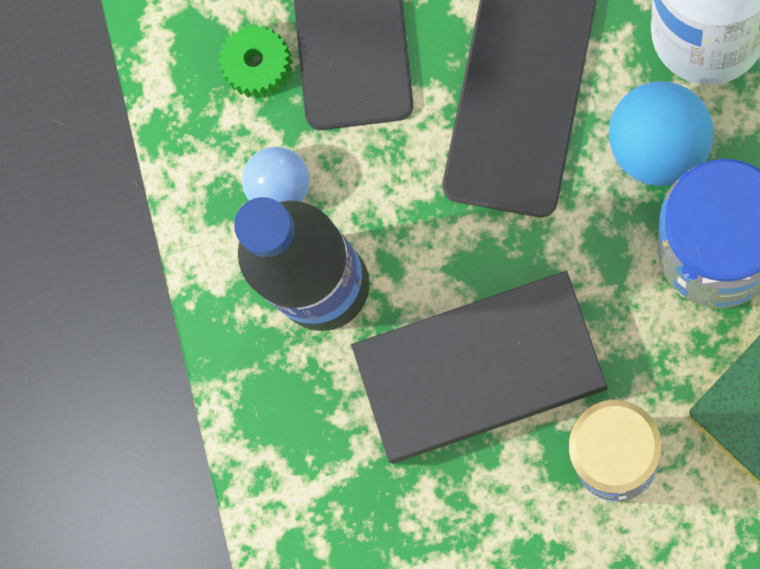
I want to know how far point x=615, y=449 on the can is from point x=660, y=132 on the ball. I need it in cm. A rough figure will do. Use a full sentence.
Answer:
The direct distance between point x=615, y=449 on the can and point x=660, y=132 on the ball works out to 21 centimetres.
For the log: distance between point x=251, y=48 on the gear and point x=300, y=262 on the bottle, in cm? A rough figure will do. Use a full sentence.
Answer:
The vector from point x=251, y=48 on the gear to point x=300, y=262 on the bottle has a length of 23 centimetres.
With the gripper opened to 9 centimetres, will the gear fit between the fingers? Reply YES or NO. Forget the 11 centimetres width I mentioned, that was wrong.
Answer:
YES
